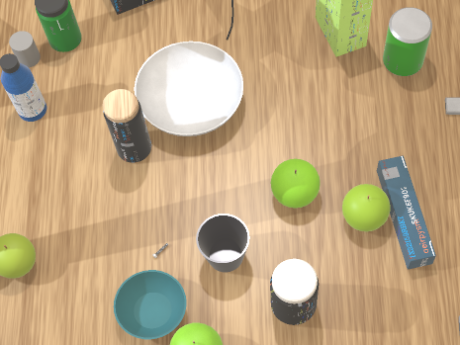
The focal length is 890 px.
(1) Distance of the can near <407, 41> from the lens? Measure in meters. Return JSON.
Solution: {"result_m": 1.51}
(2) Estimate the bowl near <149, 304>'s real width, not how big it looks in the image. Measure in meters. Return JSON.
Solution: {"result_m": 0.11}
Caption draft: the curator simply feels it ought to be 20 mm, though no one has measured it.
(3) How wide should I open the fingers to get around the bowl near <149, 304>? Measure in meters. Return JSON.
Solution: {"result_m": 0.11}
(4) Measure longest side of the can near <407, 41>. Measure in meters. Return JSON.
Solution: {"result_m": 0.12}
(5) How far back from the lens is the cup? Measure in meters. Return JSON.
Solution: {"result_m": 1.49}
